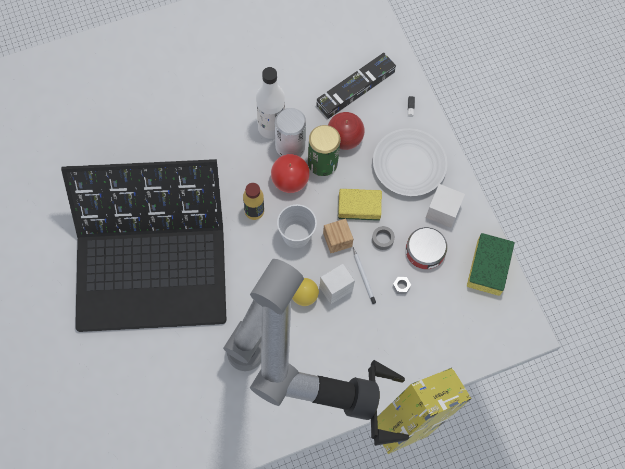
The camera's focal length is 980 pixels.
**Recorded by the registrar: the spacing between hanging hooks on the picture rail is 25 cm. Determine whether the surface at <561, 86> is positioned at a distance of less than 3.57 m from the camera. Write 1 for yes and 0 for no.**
1

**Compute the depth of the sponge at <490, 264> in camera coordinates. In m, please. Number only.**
2.03

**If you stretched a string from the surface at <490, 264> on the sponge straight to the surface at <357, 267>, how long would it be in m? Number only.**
0.28

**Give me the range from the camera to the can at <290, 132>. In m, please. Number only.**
2.03

